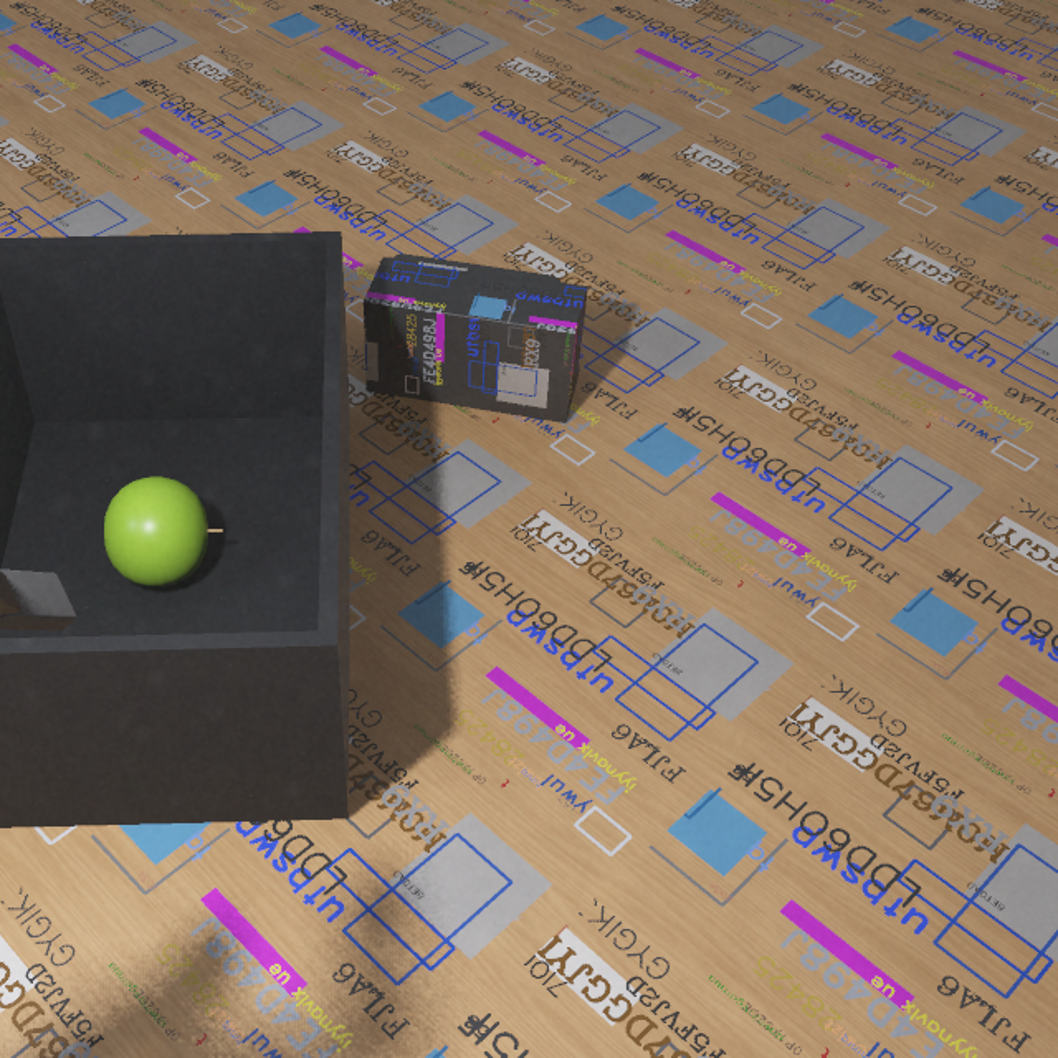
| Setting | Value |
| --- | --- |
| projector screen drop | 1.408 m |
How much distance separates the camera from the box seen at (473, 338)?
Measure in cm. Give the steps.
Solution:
True size ≈ 10.6 cm
Edge pixels: (461, 406), (480, 272)
Size in pixels = √((480 - 461)² + (406 - 272)²) = 135 px
Focal length ≈ 1430 px
Distance from the camera = focal length × true size / size in pixels = 1430 × 10.6 / 135 = 112.3 cm
